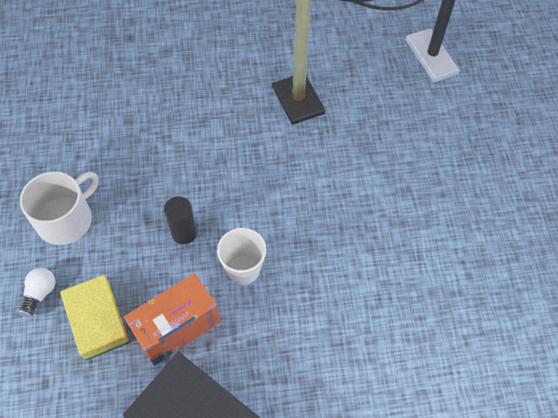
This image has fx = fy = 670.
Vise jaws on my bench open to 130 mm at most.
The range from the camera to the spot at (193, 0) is 1349 mm.
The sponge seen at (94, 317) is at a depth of 996 mm.
